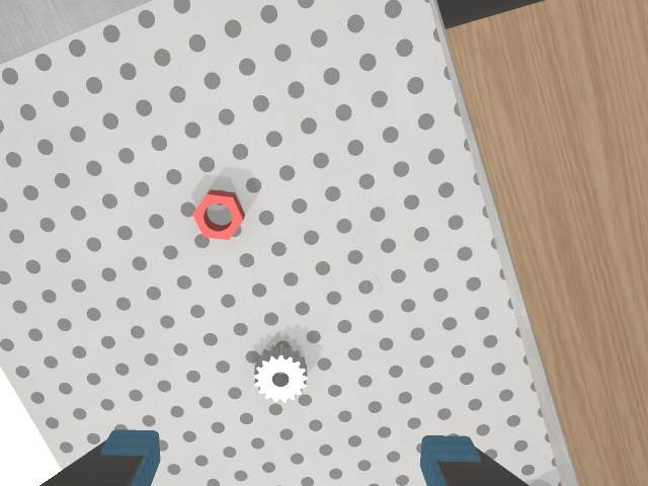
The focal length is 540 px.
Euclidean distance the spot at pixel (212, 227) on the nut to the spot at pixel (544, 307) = 920 mm
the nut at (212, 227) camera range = 317 mm
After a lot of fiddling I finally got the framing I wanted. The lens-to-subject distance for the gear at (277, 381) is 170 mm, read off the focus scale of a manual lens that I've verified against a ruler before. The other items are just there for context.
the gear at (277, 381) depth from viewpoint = 170 mm
